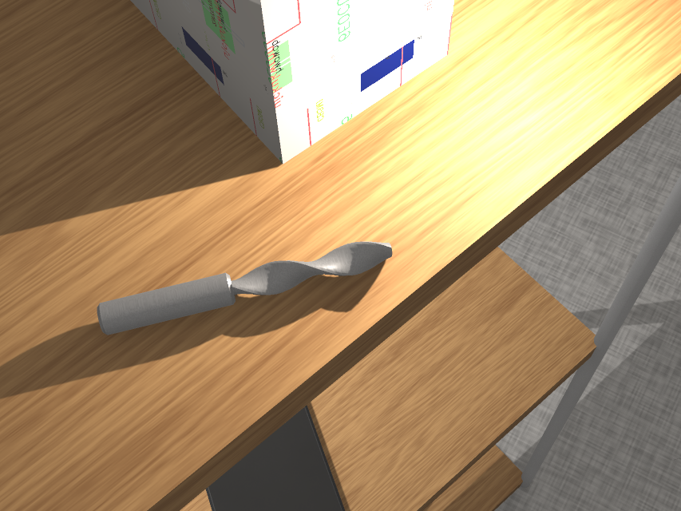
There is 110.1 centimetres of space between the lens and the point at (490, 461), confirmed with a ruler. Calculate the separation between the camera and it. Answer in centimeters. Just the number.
110.1
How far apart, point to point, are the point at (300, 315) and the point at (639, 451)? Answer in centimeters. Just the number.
90.2
